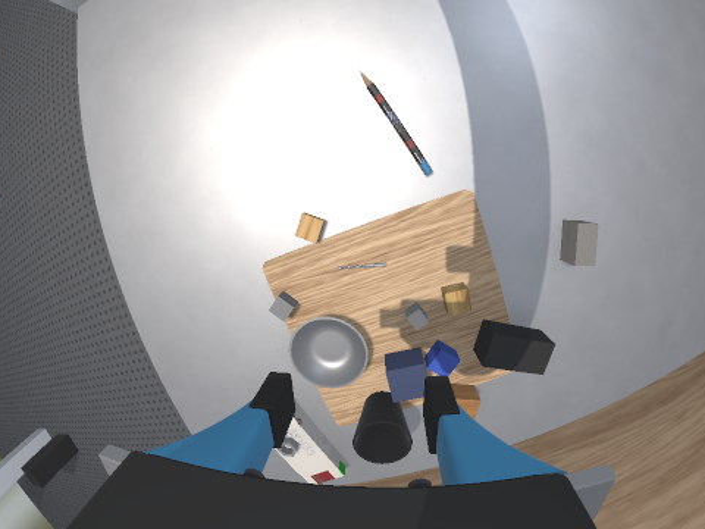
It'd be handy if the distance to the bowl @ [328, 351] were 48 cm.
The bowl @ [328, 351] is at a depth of 43 cm.
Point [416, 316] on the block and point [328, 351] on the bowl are 12.4 cm apart.
